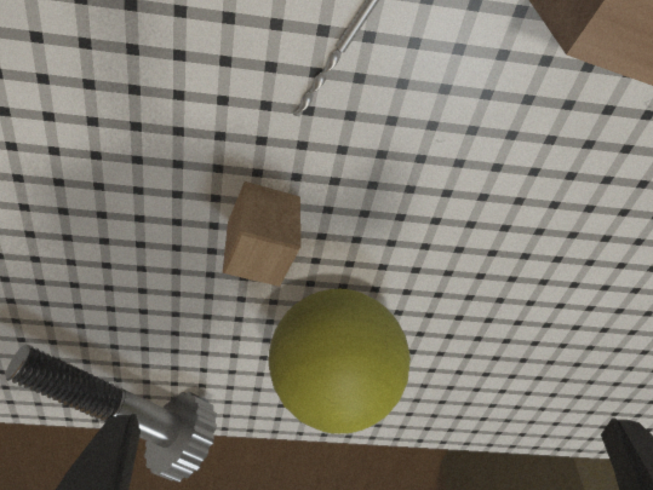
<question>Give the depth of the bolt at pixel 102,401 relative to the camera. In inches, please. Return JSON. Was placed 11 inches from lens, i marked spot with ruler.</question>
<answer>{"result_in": 11}</answer>
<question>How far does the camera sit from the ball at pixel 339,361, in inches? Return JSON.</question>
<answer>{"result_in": 8.9}</answer>
